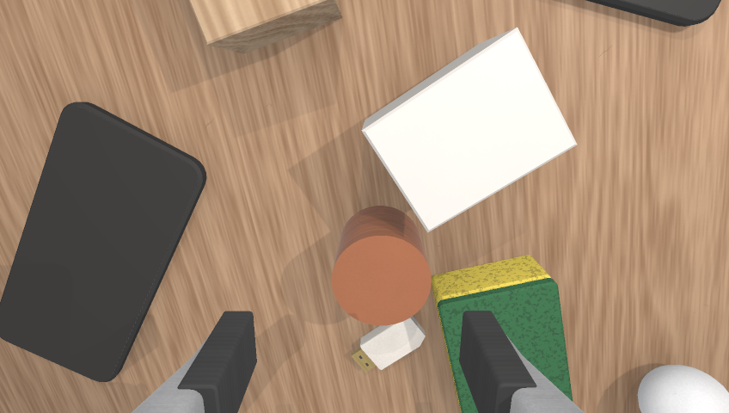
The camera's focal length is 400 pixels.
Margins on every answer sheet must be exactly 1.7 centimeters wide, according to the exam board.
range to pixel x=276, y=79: 19.3 centimeters
